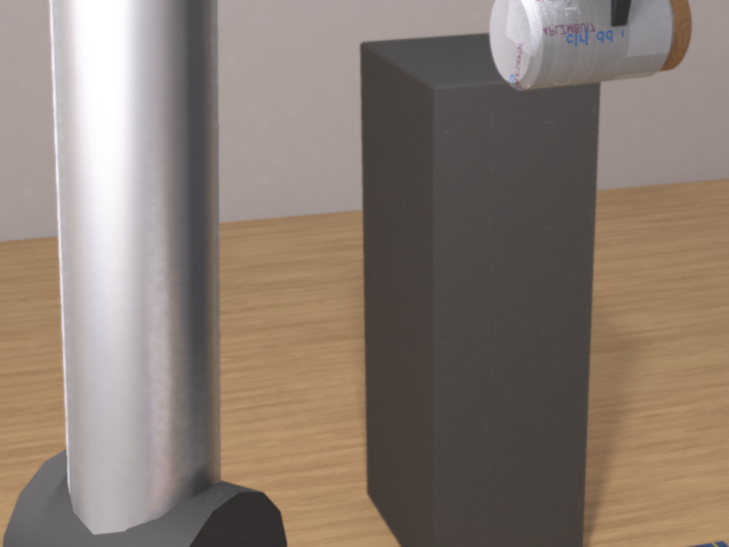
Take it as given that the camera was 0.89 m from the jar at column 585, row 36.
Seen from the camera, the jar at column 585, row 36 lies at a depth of 0.89 m.
